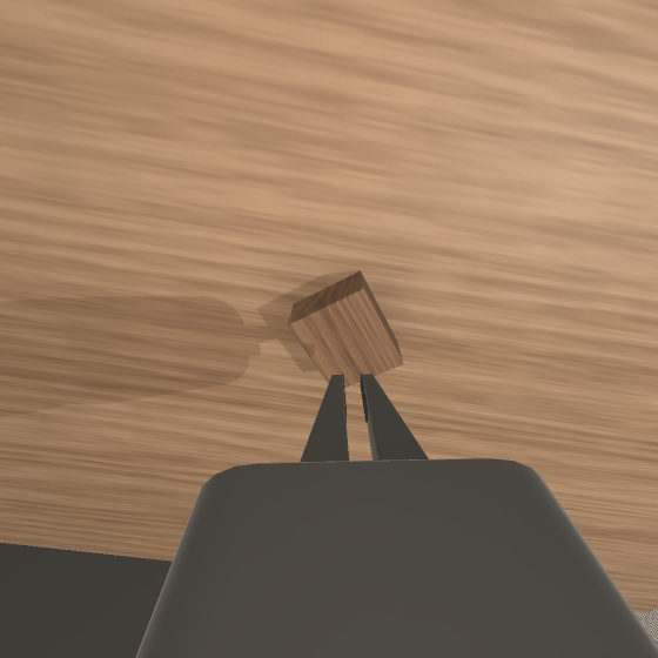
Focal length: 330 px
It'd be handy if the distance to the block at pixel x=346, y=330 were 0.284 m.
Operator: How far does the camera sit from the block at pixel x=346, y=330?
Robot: roughly 0.176 m
